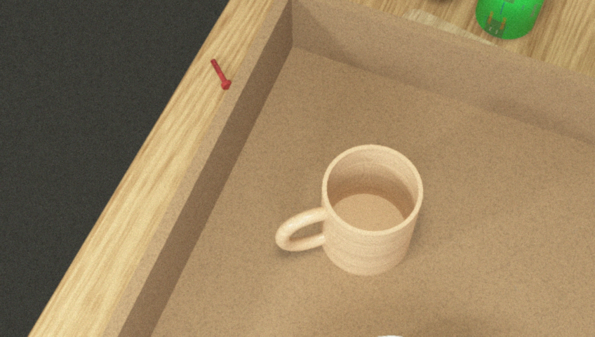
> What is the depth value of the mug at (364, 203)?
About 66 cm.
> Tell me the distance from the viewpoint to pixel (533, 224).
Estimated at 65.6 cm.
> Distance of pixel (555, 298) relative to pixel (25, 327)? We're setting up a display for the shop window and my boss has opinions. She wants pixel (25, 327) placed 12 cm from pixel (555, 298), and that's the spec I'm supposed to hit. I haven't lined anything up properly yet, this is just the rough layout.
Roughly 95.6 cm in a straight line.
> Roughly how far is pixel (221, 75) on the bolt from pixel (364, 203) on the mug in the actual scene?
I'd say 16.7 cm.
